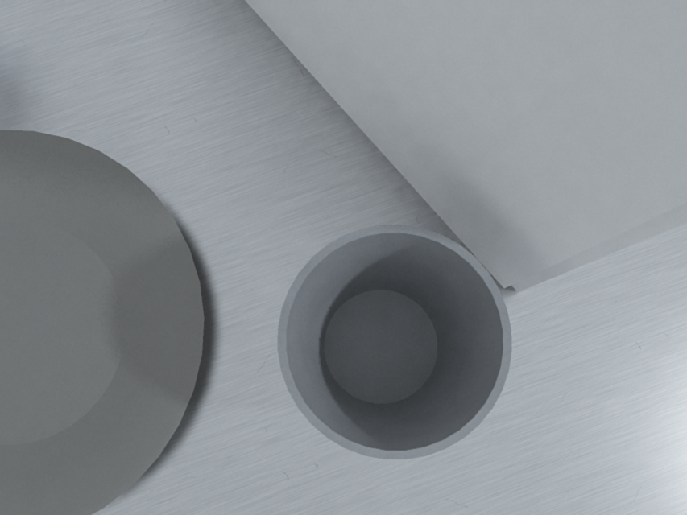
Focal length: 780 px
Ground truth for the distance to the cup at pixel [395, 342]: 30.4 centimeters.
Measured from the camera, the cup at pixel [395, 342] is 30.4 centimeters away.
